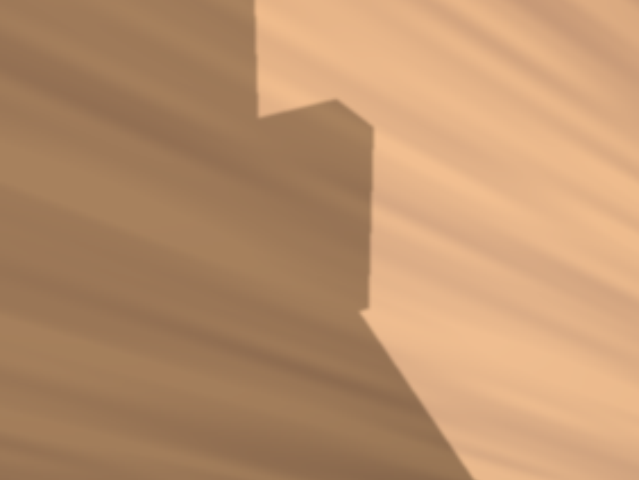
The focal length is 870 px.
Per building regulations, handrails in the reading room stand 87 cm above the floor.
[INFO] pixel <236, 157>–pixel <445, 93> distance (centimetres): 2
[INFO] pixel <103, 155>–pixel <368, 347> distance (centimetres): 3
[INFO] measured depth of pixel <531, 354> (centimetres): 9
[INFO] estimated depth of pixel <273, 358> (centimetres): 8
